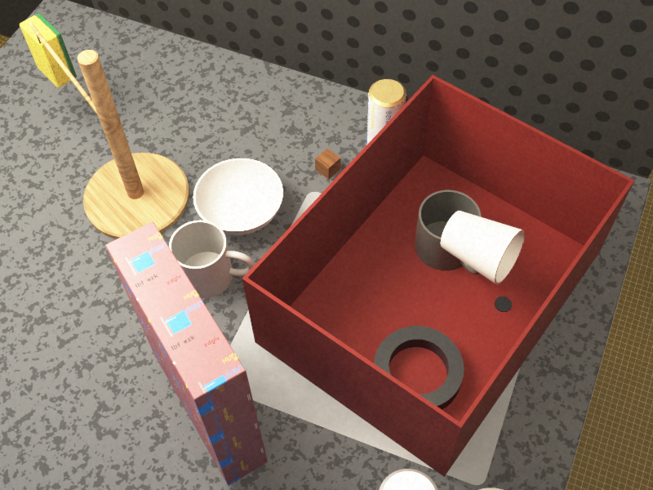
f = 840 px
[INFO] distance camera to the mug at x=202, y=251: 47 inches.
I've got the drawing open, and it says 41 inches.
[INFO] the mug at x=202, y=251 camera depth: 41 inches.
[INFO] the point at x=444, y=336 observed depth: 38 inches.
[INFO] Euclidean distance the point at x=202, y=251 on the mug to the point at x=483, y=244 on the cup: 14 inches.
